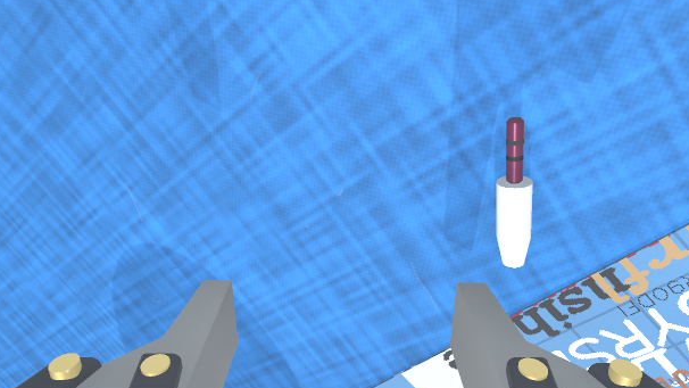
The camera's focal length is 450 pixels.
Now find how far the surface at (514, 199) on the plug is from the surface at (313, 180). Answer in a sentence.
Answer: The distance from the surface at (514, 199) on the plug to the surface at (313, 180) is 5 cm.
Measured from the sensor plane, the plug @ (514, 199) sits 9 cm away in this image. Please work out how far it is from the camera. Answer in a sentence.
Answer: In camera coordinates, the plug @ (514, 199) has a depth of 9 cm.
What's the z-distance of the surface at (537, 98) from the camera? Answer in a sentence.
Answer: The distance between the lens and the surface at (537, 98) is 9 cm.
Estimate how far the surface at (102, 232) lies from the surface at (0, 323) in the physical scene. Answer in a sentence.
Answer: The Euclidean distance from the surface at (0, 323) to the surface at (102, 232) measures 8 cm.
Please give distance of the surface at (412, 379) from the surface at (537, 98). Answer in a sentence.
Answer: The vector from the surface at (412, 379) to the surface at (537, 98) has a length of 8 cm.
